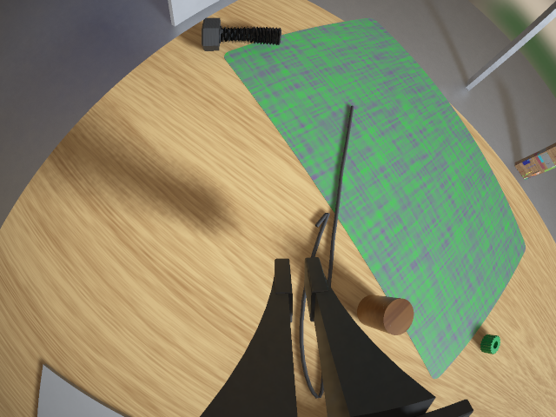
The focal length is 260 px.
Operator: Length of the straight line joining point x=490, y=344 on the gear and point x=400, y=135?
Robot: roughly 25.1 cm
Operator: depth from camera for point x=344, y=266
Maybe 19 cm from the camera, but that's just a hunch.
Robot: roughly 20.2 cm
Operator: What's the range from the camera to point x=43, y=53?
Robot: roughly 104.5 cm
